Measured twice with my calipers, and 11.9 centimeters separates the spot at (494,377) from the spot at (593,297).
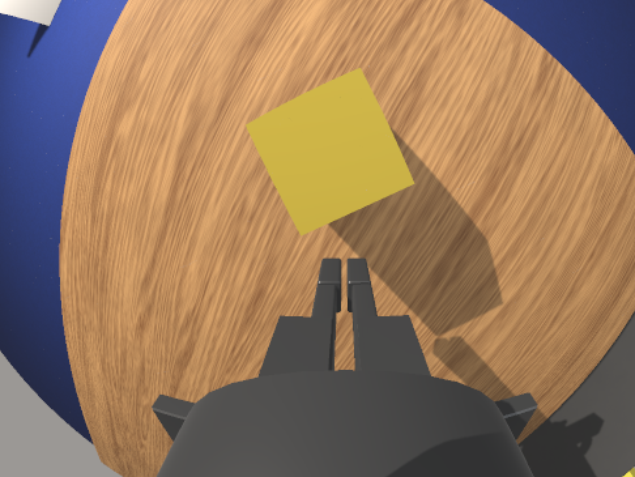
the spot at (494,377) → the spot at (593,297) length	11.9 centimeters
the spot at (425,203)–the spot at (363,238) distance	4.2 centimeters
